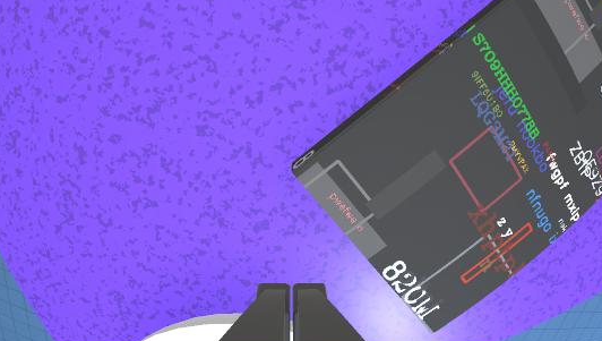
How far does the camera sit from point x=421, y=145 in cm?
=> 18.6 centimetres
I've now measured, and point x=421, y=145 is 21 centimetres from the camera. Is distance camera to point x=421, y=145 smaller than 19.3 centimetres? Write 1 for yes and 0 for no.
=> 0
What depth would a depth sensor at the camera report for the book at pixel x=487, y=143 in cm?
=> 21 centimetres
